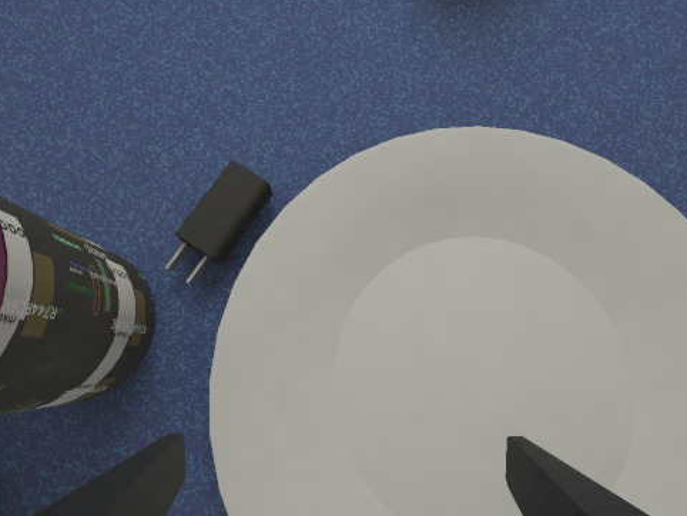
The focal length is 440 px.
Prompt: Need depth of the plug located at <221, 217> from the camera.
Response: 21.4 cm.

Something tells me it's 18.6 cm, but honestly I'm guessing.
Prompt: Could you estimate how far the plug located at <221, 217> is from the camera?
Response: 21.4 cm.

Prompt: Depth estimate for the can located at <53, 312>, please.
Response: 13.7 cm.

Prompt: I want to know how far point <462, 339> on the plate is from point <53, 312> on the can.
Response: 17 cm.

